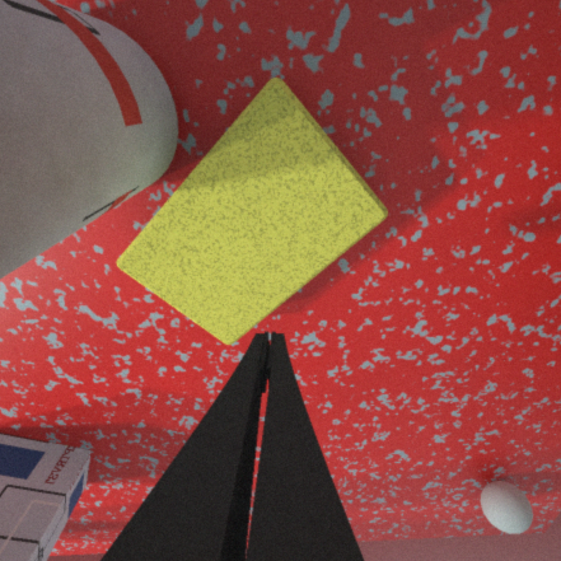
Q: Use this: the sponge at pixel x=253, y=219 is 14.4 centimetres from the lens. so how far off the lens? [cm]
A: 14.4 centimetres
